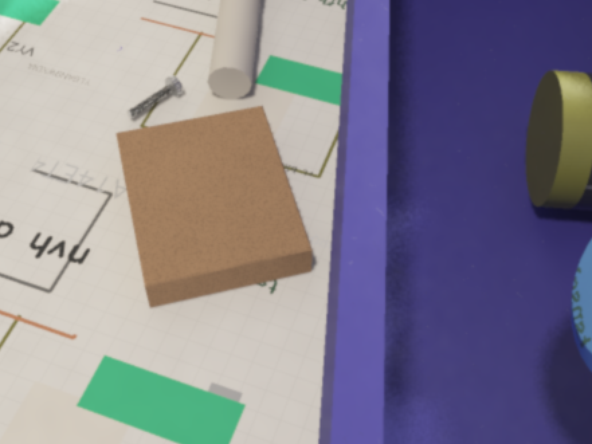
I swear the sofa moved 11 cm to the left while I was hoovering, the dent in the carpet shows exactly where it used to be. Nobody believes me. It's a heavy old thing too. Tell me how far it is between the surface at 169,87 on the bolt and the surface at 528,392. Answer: 25.1 cm
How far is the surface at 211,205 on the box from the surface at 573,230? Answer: 18.3 cm
